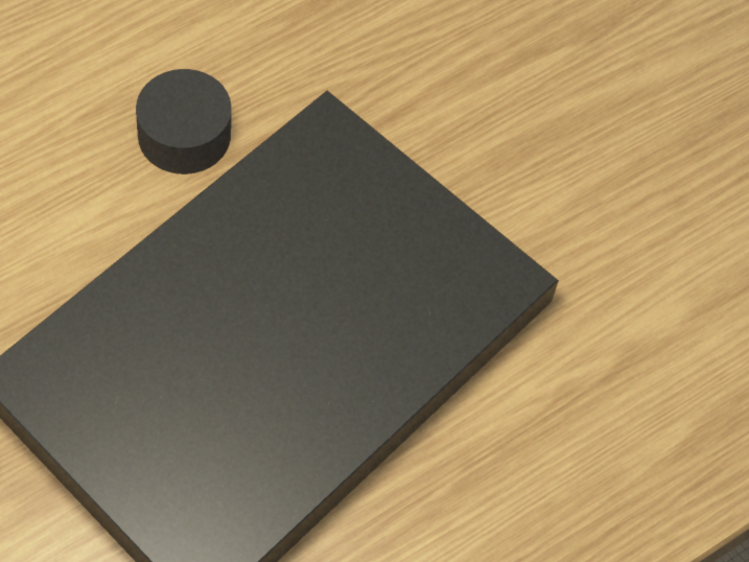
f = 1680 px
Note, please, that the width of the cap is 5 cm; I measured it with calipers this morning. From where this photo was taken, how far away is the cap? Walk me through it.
True size = 5.0 cm (as stated)
Opposite edges: (137, 121), (230, 121)
Size in the image = 230 - 137 = 93 px
Distance from the camera = focal length * true size / size in the image = 1680 * 5.0 / 93 = 90.3 cm
